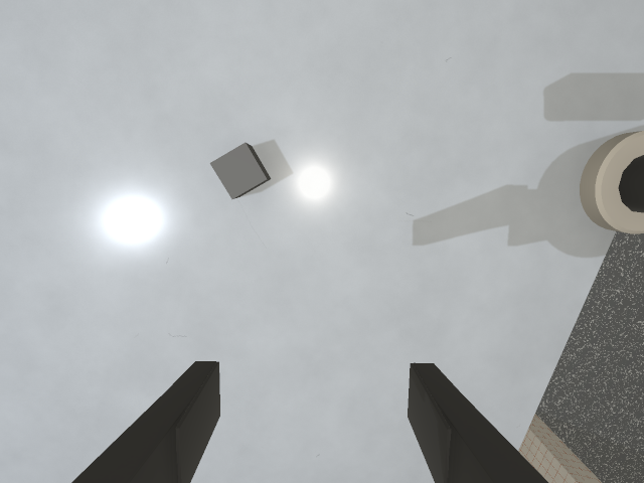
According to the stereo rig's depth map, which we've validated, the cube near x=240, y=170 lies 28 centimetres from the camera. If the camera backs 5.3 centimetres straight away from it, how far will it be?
It works out to 33.3 centimetres.

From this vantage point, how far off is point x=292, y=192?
Depth: 31.9 centimetres.

